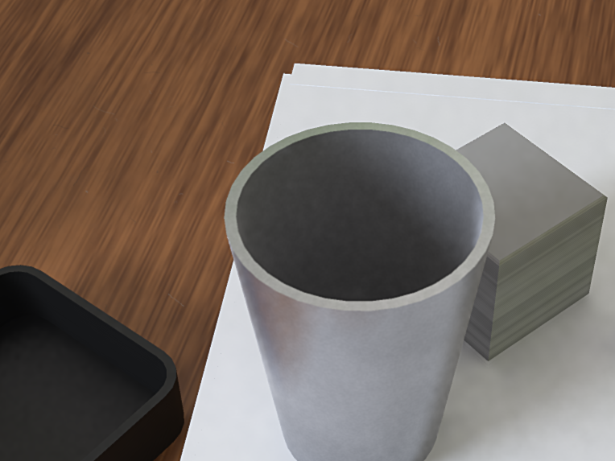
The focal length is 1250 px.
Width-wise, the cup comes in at 63 mm.
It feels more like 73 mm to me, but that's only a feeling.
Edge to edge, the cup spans 63 mm.
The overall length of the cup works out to 104 mm.
